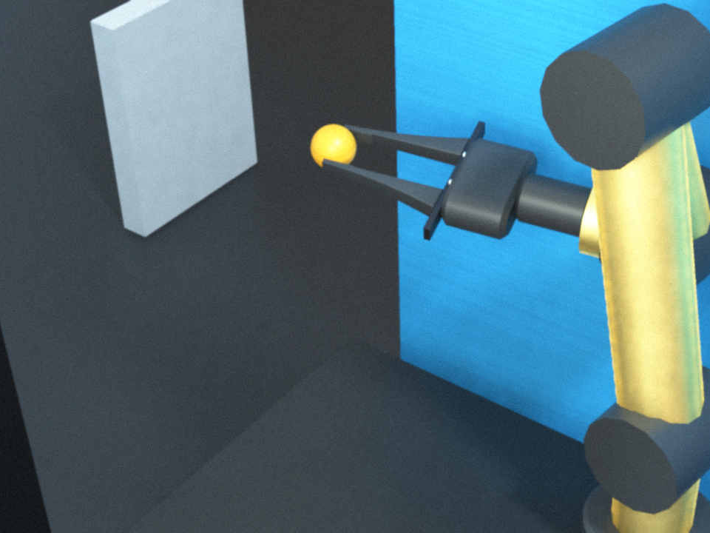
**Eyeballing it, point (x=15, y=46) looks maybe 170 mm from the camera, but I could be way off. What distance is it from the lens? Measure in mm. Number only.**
3797

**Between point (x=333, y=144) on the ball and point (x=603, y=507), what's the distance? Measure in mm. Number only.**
381

